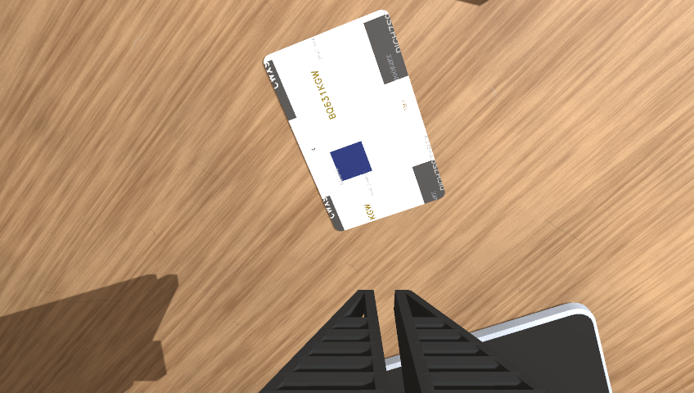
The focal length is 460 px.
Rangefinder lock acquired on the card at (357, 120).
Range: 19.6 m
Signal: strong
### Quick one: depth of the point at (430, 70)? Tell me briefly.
The point at (430, 70) sits about 18.8 cm away.

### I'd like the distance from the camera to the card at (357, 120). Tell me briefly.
It looks closer to 19.6 cm, so I'd double-check that 19.6 m.

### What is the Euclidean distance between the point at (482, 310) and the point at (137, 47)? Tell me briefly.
About 20.3 cm.

